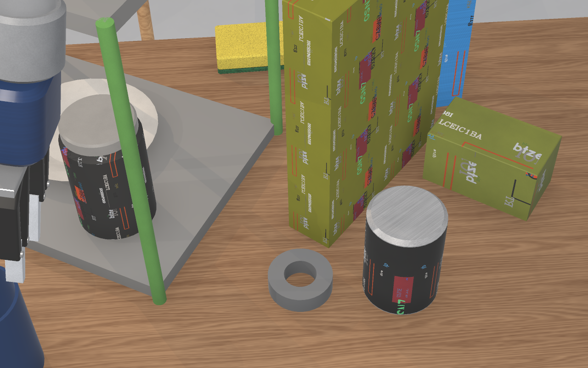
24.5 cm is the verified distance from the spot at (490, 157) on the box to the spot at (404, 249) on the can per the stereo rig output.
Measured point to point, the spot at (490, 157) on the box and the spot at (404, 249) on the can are 24.5 cm apart.
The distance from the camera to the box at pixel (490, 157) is 130.9 cm.
